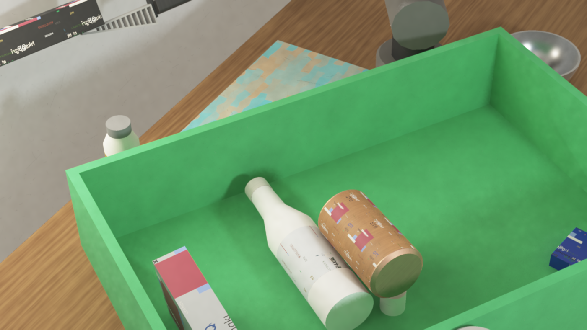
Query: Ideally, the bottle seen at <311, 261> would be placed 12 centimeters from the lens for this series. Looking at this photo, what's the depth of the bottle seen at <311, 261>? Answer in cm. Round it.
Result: ~116 centimeters.
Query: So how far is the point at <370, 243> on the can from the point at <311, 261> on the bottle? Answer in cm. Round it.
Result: ~8 centimeters.
